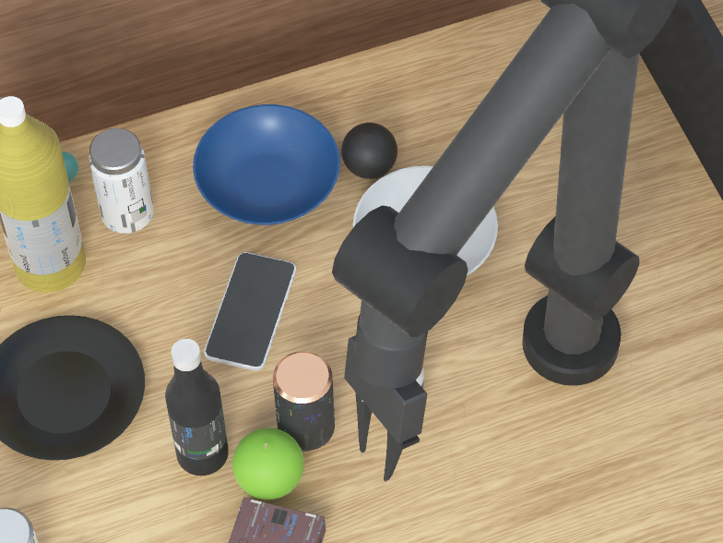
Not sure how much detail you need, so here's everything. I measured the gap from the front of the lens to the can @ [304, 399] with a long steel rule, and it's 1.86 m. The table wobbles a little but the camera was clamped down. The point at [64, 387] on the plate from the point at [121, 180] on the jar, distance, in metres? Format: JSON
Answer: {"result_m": 0.21}
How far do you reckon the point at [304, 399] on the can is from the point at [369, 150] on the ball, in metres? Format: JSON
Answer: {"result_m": 0.32}
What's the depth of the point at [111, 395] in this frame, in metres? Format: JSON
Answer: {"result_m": 1.97}
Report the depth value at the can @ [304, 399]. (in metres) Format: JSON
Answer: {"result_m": 1.86}
